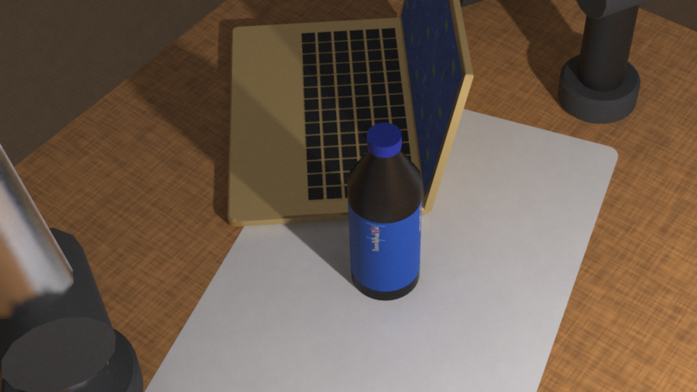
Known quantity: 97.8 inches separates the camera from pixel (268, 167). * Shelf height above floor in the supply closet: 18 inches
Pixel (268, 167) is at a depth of 97.8 inches.
